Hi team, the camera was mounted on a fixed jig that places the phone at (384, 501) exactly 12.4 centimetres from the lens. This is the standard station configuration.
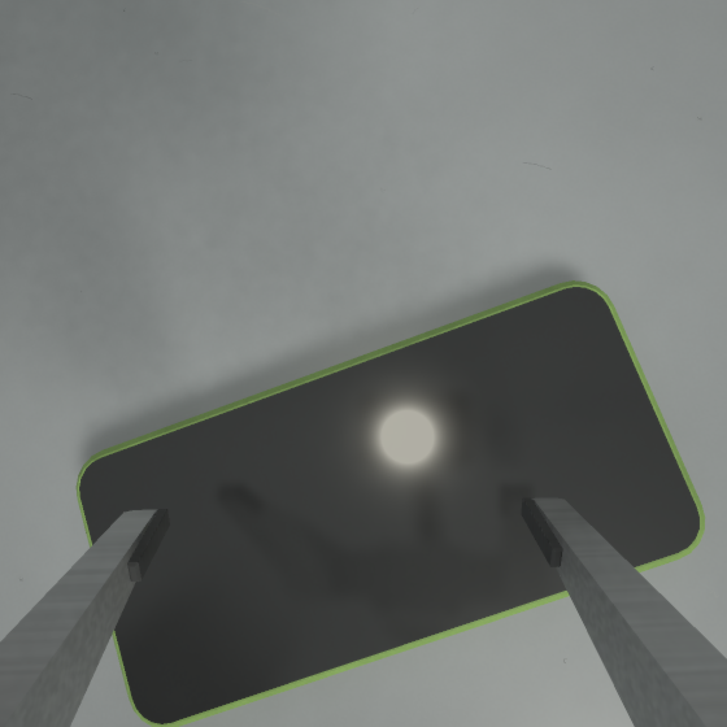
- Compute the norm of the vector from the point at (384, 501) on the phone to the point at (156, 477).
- 5.8 centimetres
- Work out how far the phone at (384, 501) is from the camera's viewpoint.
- 12.4 centimetres
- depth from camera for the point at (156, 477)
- 13 centimetres
